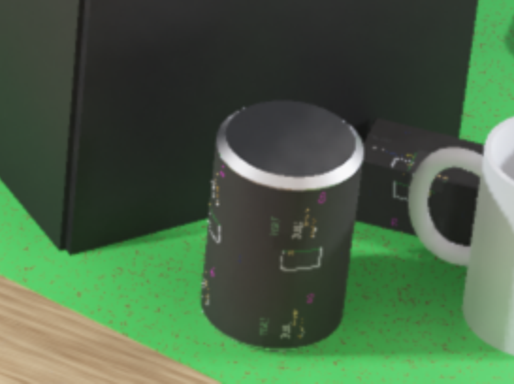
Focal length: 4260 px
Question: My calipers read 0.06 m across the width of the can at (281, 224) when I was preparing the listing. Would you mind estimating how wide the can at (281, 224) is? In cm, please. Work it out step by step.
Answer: Physical size: about 6.0 cm (given)
So the width is 6.0 cm.
